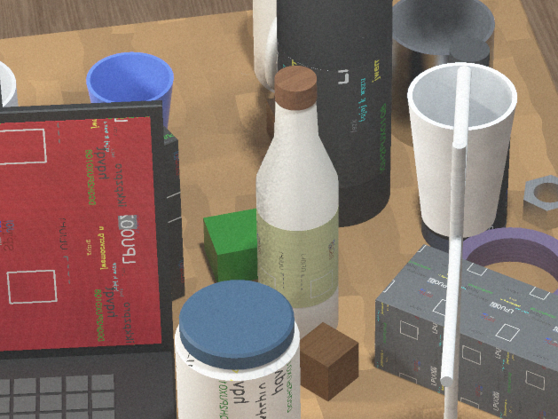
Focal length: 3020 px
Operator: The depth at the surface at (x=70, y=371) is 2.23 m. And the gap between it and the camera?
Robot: The camera is 2.23 m from the surface at (x=70, y=371).
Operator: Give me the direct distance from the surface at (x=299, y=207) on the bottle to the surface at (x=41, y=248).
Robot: I get 0.19 m.
